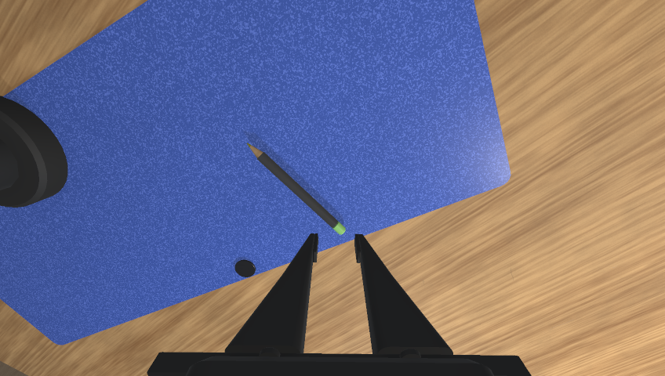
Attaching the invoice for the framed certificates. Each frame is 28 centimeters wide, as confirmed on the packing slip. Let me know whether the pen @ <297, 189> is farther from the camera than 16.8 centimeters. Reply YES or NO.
YES.
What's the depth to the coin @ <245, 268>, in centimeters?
25.3 centimeters.
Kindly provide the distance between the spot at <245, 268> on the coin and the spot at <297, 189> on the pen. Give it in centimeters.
10.5 centimeters.
